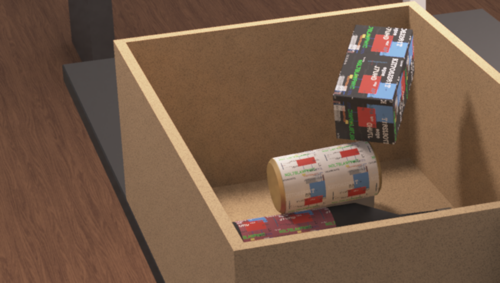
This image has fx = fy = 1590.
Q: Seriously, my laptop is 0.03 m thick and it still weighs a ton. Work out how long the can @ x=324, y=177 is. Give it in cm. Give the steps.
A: Depth ≈ 183.4 cm
Opposite edges: (268, 188), (380, 165)
Size in pixels = √((380 − 268)² + (188 − 165)²) = 114 px
Actual size = depth × size in pixels ÷ focal length = 183.4 × 114 ÷ 1590 = 13.1 cm
